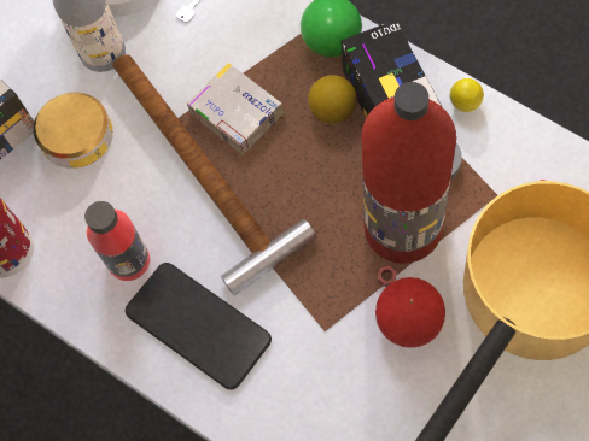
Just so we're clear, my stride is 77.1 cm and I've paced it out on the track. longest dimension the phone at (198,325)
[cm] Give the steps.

Distance ≈ 114.2 cm
Endpoints: (144, 285), (254, 365)
Apparent size = √((254 - 144)² + (365 - 285)²) = 136 px
Focal length ≈ 1070 px
Actual size = distance · apparent size / focal length = 114.2 · 136 / 1070 = 14.5 cm
